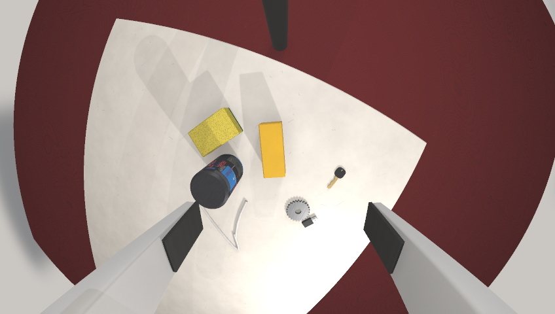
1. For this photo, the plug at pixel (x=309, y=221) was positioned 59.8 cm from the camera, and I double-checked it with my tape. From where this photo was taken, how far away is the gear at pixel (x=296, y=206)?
58.8 cm
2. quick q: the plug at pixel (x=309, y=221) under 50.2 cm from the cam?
nope
